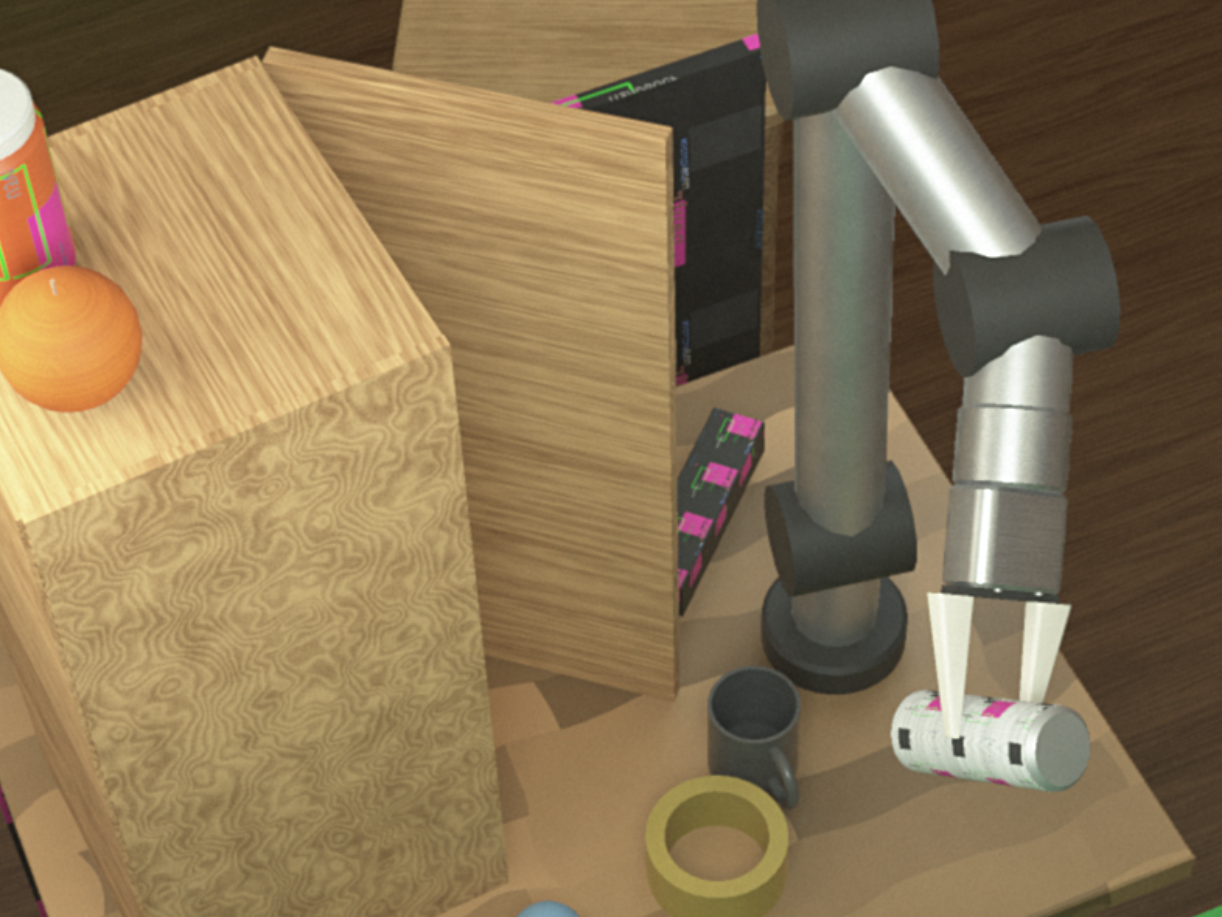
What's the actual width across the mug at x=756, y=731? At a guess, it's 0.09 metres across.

about 0.07 metres

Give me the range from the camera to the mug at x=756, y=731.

about 2.18 metres

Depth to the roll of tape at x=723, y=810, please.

about 2.12 metres

